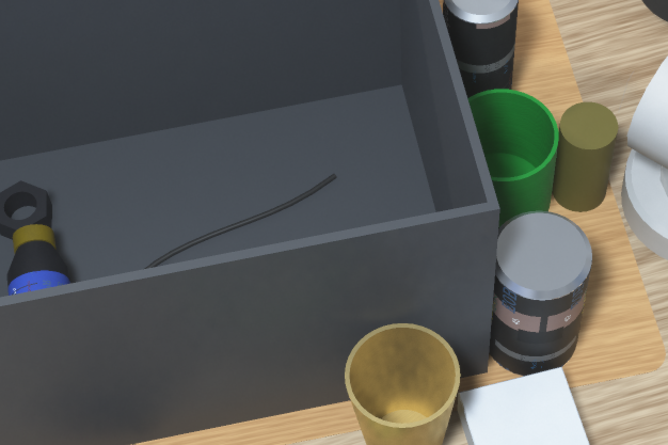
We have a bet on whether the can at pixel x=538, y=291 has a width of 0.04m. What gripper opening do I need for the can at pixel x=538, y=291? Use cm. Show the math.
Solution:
Distance ~ 102.1 cm
Opposite edges: (494, 290), (585, 297)
Size in pixels = sqrt((585 - 494)**2 + (297 - 290)**2) = 91 px
Focal length ~ 1580 px
Physical size = distance * size in pixels / focal length = 102.1 * 91 / 1580 = 5.9 cm
